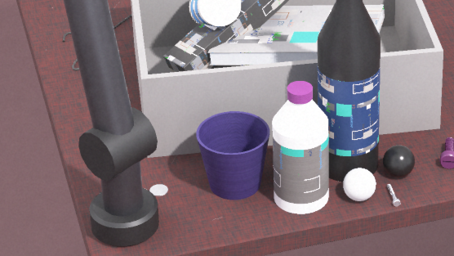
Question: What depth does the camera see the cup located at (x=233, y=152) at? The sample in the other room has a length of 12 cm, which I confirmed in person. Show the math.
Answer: Actual span ≈ 8.1 cm
Edge pixels: (203, 163), (267, 146)
Span in pixels = √((267 - 203)² + (163 - 146)²) = 66 px
Focal length ≈ 1580 px
Depth = focal length · actual span / span in pixels = 1580 · 8.1 / 66 = 193.9 cm
